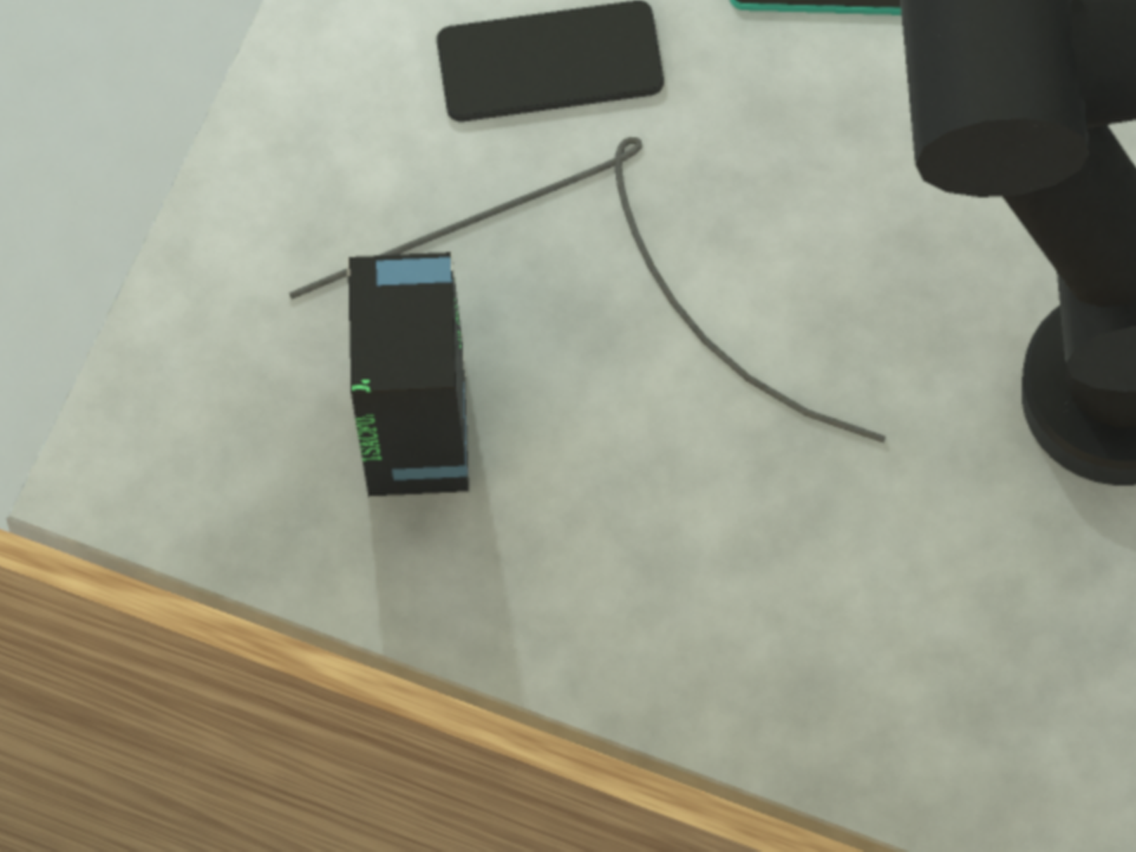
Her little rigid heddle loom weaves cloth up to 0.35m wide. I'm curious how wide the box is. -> Edge to edge, the box spans 0.07m.
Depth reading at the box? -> The distance from the camera to the box is 3.33m.
